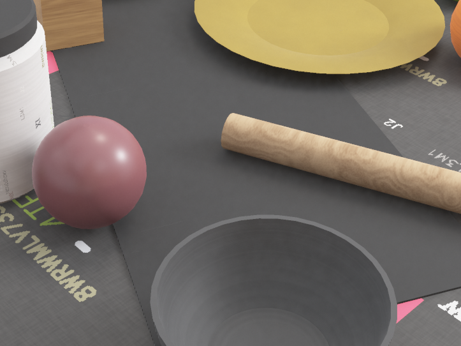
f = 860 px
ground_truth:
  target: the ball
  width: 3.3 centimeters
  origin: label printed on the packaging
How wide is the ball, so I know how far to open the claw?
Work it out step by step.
True span ≈ 3.3 cm (from the question)
There's nothing to calculate: the width is 3.3 cm.
